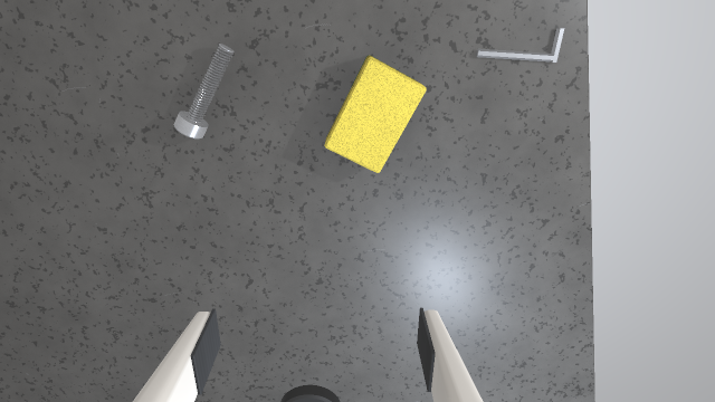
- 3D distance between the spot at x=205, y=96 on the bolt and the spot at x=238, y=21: 8 cm.
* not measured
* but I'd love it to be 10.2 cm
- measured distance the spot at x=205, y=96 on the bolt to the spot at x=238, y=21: 8 cm.
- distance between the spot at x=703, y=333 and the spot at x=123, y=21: 204.4 cm.
